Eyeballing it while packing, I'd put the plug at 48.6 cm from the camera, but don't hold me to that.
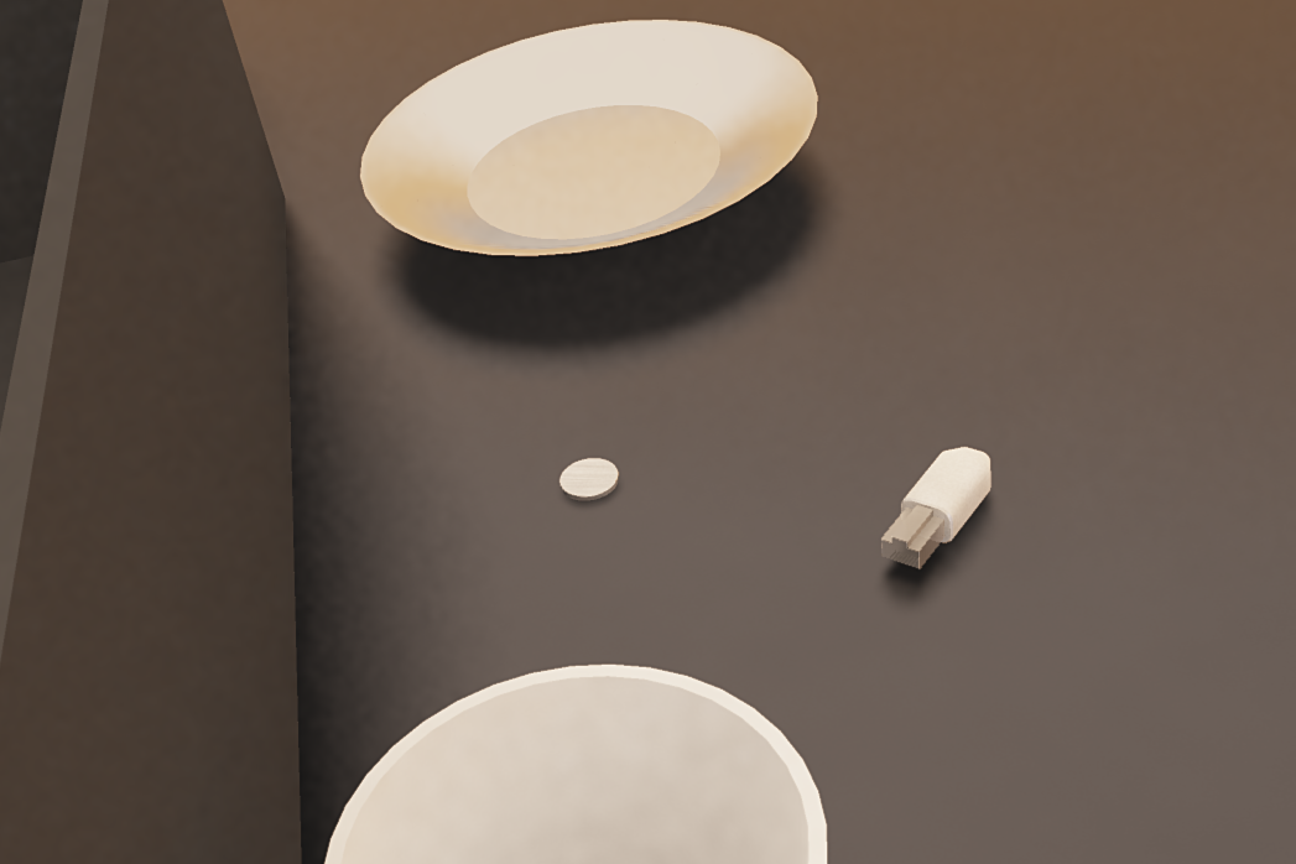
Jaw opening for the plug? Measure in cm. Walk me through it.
Distance ≈ 47.3 cm
Edges: (912, 488), (961, 526)
Size in the image = √((961 − 912)² + (526 − 488)²) = 62 px
Focal length ≈ 1710 px
Real size = distance × size in the image / focal length = 47.3 × 62 / 1710 = 1.7 cm
